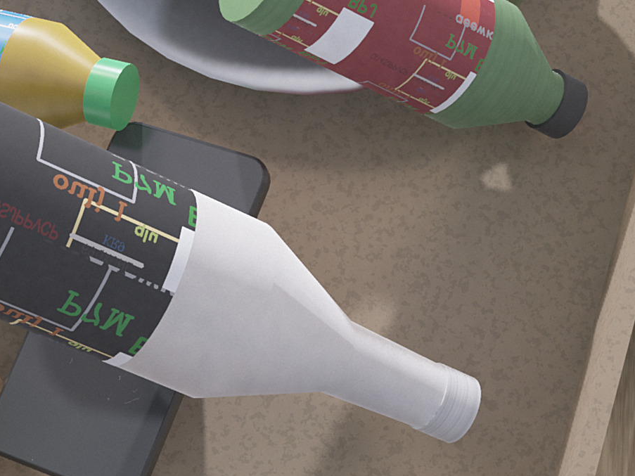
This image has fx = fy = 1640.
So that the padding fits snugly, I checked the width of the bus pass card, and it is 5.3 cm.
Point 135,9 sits 79 cm from the camera.
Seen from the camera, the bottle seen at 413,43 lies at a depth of 70.1 cm.
